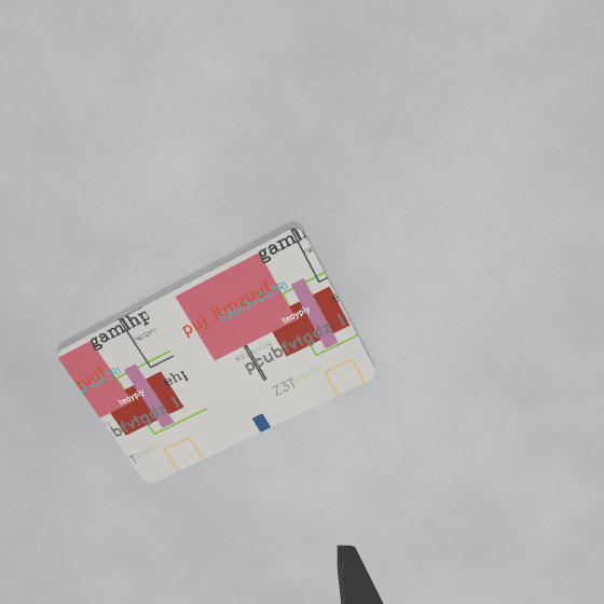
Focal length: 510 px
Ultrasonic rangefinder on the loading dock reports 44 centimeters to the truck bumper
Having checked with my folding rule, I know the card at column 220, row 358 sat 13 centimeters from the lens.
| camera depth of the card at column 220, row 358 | 13 centimeters |
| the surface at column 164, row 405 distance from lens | 13 centimeters |
